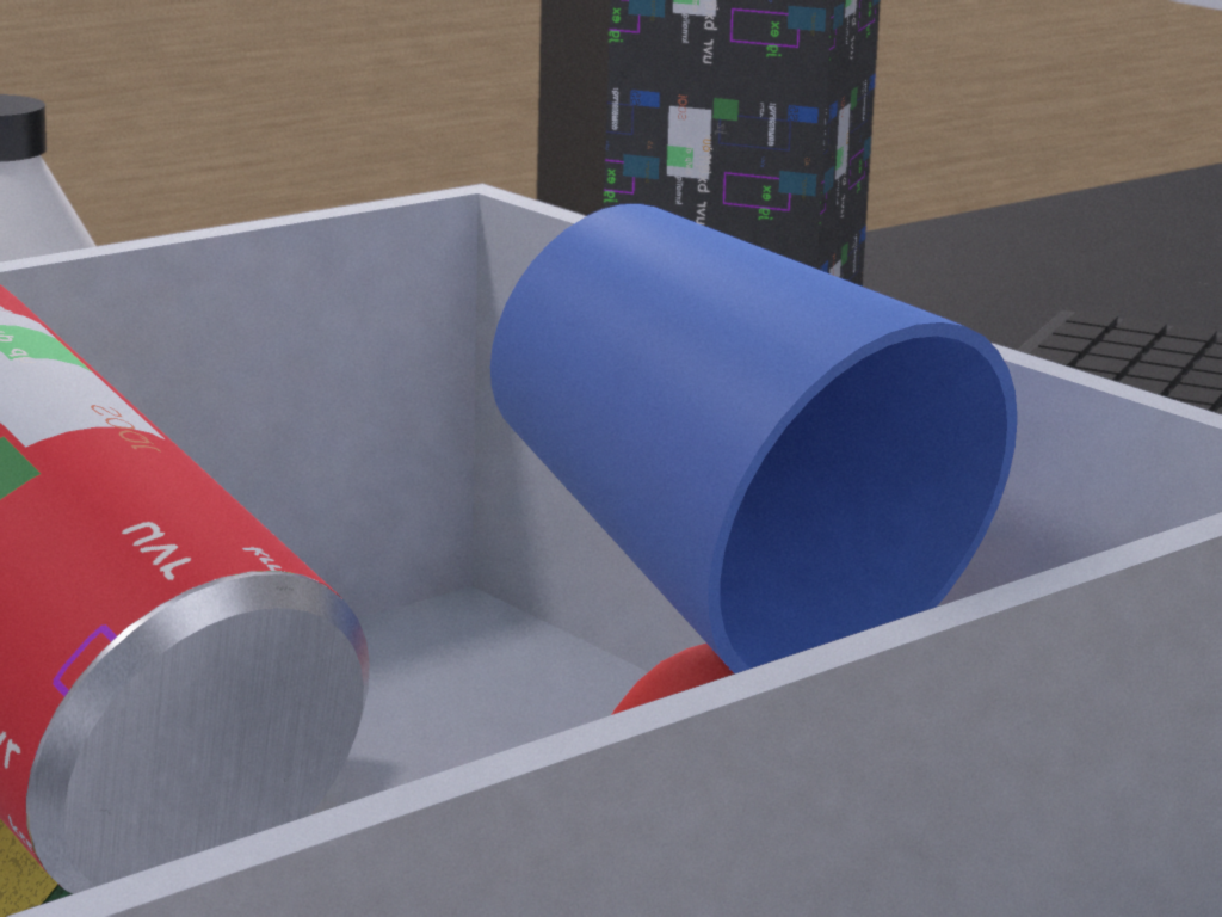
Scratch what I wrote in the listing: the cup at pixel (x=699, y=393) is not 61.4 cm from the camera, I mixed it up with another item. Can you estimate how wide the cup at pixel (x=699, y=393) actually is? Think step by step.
Distance from the camera ≈ 54.3 cm
Endpoints: (674, 607), (805, 265)
Span in pixels = √((805 - 674)² + (607 - 265)²) = 366 px
Focal length ≈ 2680 px
True span = distance from the camera × span in pixels / focal length = 54.3 × 366 / 2680 = 7.4 cm
